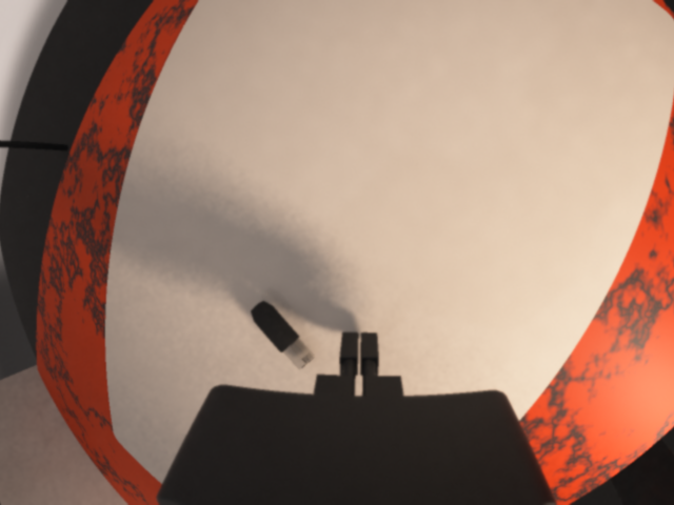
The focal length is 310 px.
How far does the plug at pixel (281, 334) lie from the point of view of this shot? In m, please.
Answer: ~0.173 m
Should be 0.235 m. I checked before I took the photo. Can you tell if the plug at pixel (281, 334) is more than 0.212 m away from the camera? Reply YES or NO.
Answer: YES
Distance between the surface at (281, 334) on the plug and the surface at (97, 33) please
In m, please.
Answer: ~3.75 m
